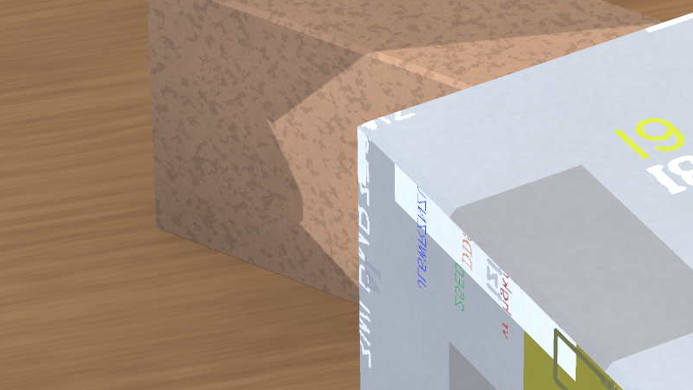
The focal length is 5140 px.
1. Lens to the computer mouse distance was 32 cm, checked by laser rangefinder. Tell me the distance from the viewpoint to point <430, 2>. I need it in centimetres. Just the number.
79
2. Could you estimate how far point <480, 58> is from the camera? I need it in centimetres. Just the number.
77.7
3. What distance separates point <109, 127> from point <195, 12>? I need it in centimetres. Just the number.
5.9
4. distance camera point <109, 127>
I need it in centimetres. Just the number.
85
